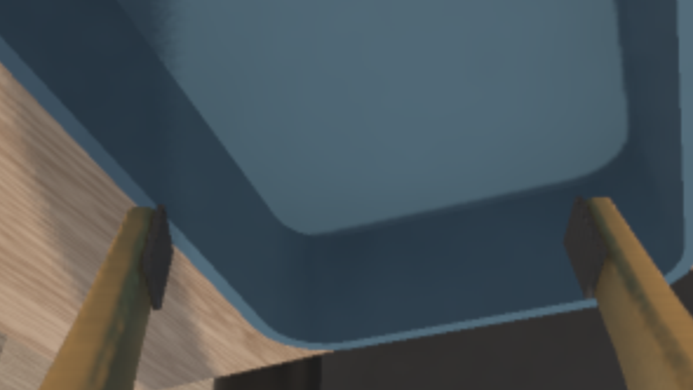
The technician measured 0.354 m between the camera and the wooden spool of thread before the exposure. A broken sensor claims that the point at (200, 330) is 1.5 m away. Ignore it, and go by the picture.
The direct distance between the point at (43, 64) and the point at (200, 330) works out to 0.296 m.
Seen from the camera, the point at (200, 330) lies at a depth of 0.482 m.
